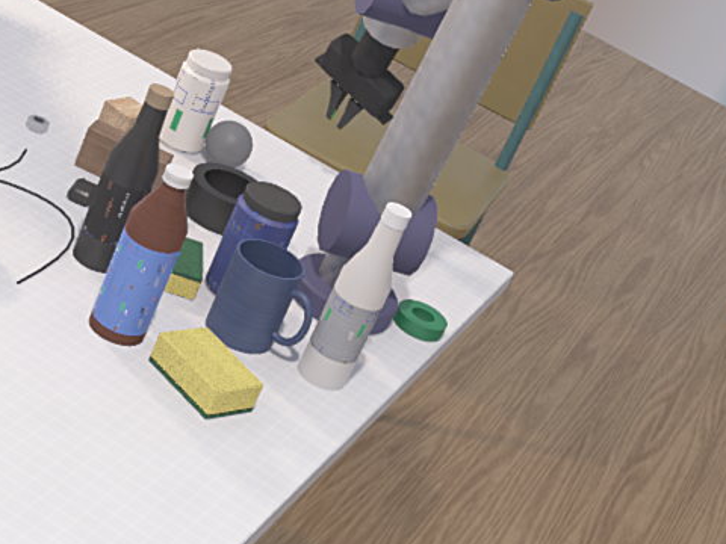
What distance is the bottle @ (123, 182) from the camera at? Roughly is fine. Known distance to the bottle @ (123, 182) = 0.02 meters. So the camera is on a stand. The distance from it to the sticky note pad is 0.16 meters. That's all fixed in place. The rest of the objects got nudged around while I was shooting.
It looks closer to 2 meters, so I'd double-check that 0.02 meters.

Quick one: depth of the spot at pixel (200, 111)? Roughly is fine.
about 2.4 meters

